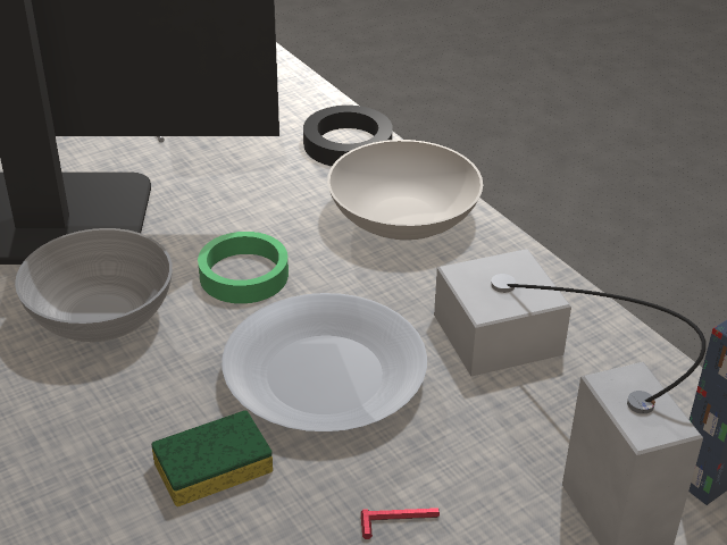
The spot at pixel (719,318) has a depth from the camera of 220.1 cm.
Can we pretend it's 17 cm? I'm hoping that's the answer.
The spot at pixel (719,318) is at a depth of 220.1 cm.
